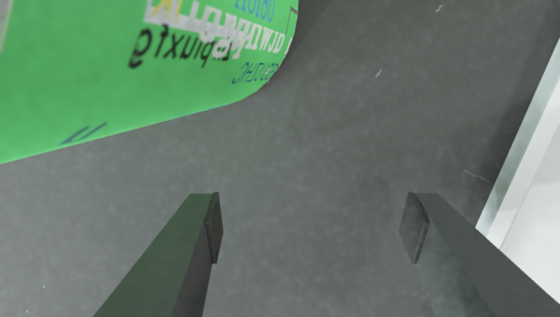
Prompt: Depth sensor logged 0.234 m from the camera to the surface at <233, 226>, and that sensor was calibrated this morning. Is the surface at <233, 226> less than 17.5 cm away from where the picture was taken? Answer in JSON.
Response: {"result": false}

